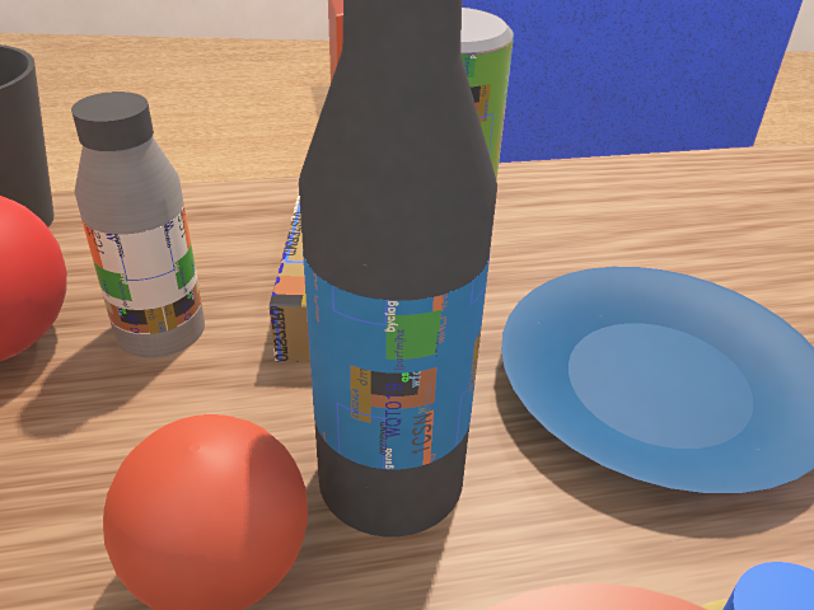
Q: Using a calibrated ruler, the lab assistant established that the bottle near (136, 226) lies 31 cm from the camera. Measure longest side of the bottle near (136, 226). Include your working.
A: Distance from the camera ≈ 31.0 cm (from the question)
Opposite edges: (102, 93), (172, 354)
Size in pixels = √((172 − 102)² + (354 − 93)²) = 270 px
Focal length ≈ 750 px
Actual size = distance from the camera × size in pixels ÷ focal length = 31.0 × 270 ÷ 750 = 11.2 cm
